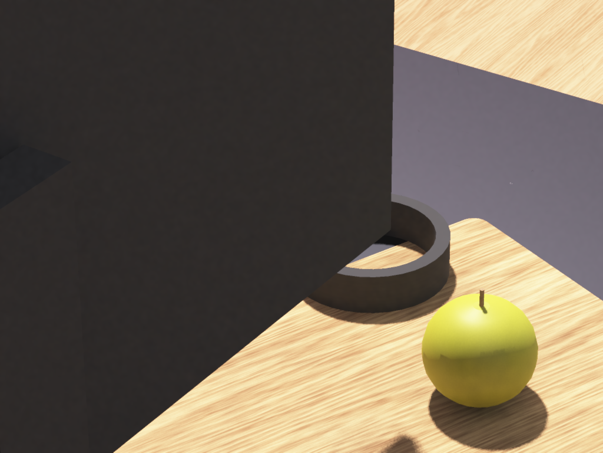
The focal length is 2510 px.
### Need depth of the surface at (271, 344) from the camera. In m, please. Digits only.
1.39

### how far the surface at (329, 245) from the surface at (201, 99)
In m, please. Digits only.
0.16

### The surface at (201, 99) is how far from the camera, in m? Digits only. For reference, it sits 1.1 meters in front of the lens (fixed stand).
1.1

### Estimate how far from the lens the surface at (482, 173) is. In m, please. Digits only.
1.52

